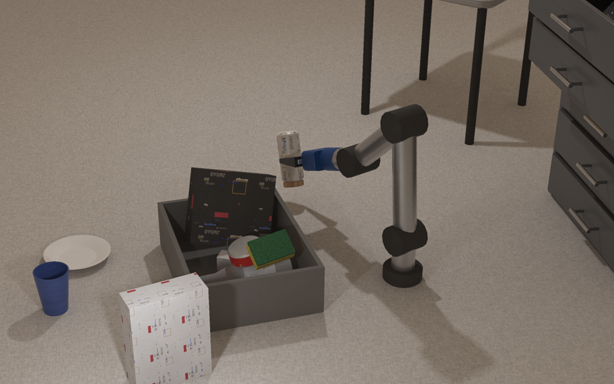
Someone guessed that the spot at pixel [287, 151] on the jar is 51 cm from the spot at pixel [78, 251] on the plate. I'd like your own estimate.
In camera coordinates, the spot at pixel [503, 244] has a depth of 248 cm.
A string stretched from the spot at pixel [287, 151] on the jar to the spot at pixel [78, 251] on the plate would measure 60 cm.
